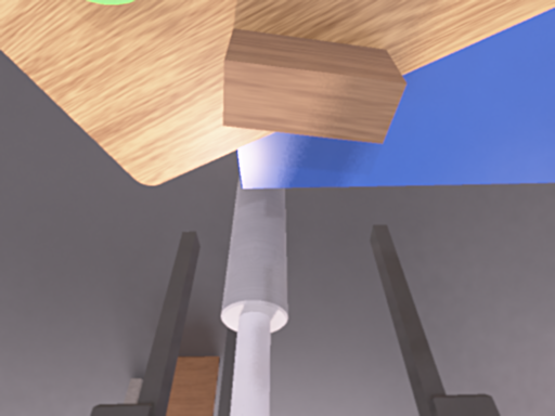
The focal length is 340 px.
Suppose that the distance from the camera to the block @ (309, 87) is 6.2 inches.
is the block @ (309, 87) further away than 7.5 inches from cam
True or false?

false

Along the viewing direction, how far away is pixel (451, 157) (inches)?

That's 9.3 inches.

